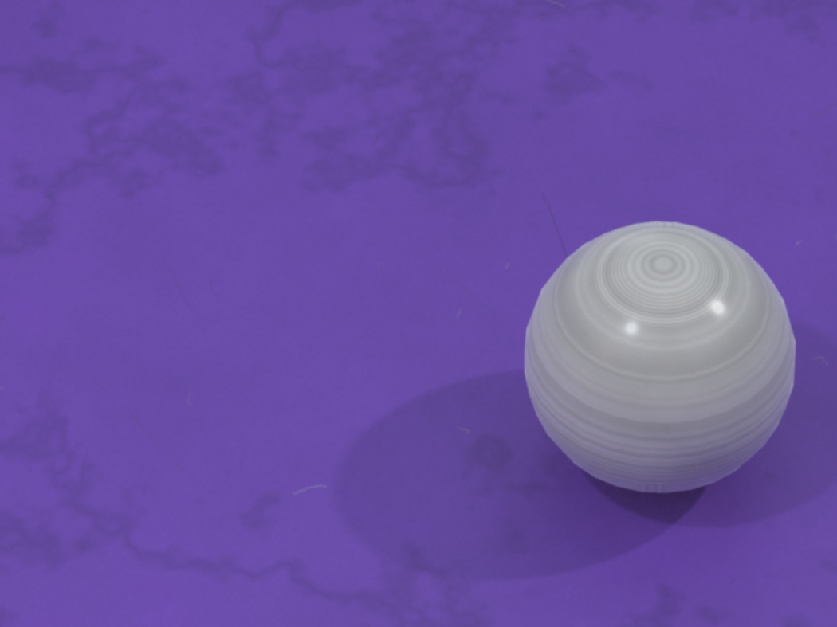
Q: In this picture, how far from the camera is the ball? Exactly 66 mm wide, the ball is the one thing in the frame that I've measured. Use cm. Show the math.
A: Physical size = 6.6 cm (as stated)
Edge pixels: (524, 350), (794, 363)
Size in pixels = sqrt((794 - 524)^2 + (363 - 350)^2) = 270 px
Focal length ≈ 4200 px
Depth = focal length * physical size / size in pixels = 4200 * 6.6 / 270 = 102.7 cm
